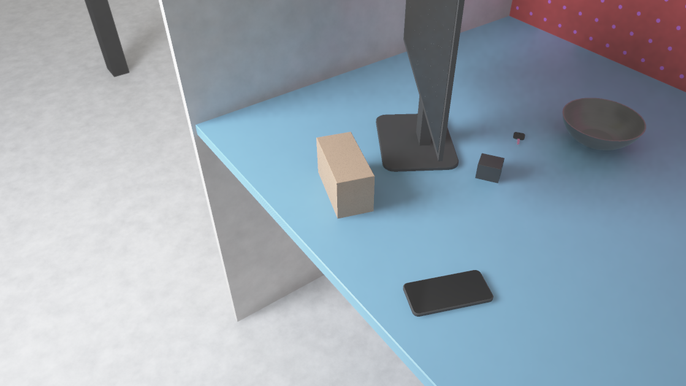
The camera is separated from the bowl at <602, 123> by 129.6 cm.
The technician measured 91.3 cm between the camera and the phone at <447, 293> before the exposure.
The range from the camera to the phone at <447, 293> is 91.3 cm.
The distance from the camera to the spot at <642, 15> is 144.9 cm.
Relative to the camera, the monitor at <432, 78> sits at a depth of 100.7 cm.
